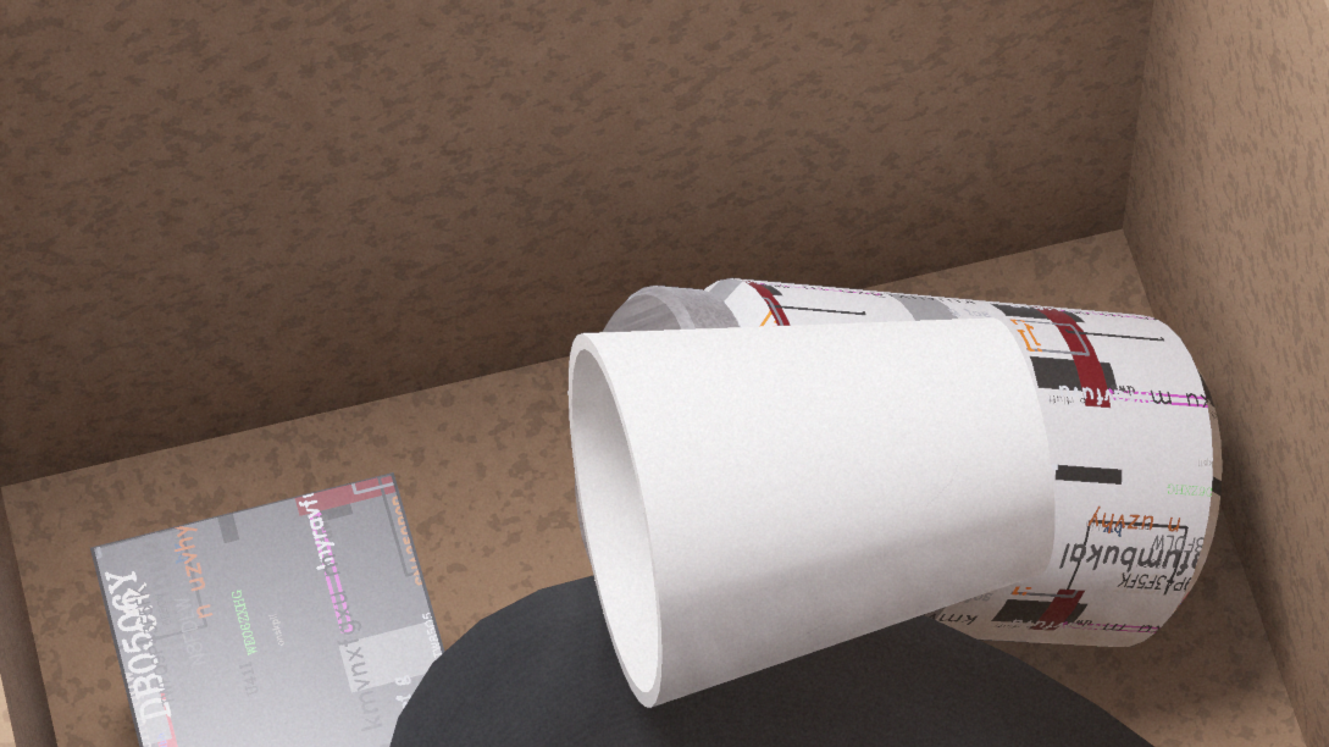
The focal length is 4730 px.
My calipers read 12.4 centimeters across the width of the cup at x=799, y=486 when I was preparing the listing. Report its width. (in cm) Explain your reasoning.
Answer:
Real size ≈ 12.4 cm, as given
So the width is 12.4 cm.
